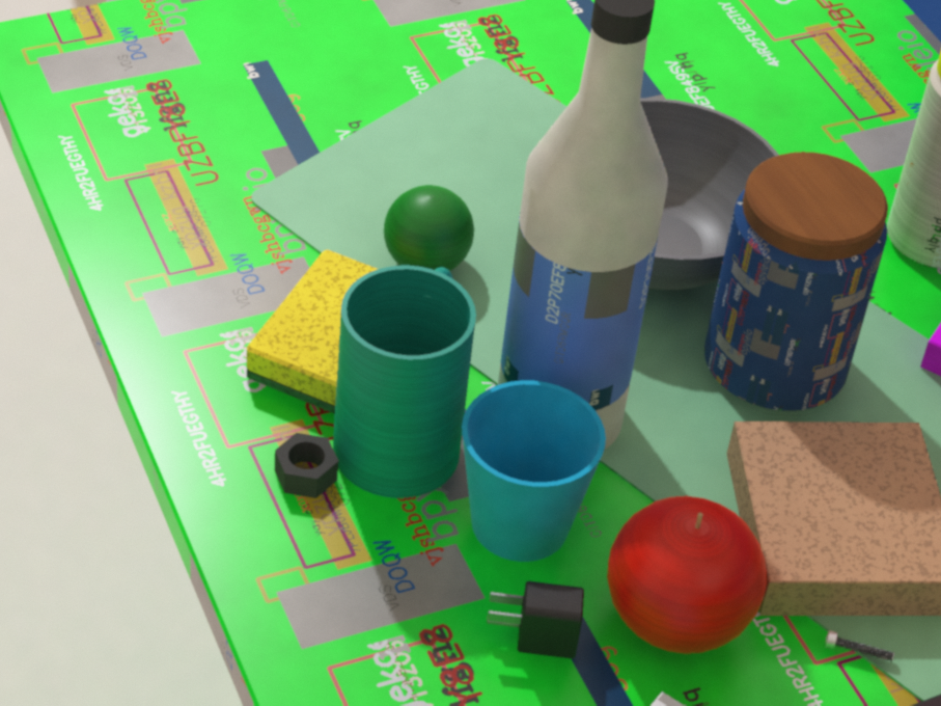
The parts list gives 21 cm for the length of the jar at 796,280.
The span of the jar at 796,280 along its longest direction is 21 cm.
